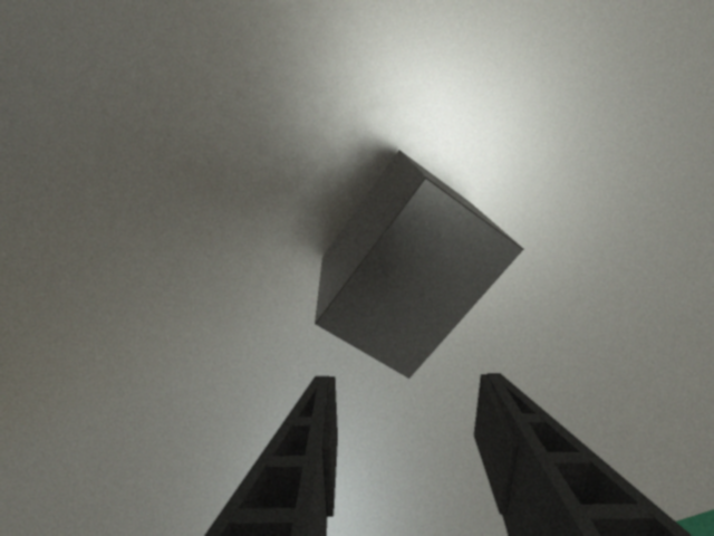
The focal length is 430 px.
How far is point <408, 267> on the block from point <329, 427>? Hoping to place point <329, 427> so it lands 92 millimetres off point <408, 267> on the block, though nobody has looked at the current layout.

79 millimetres.

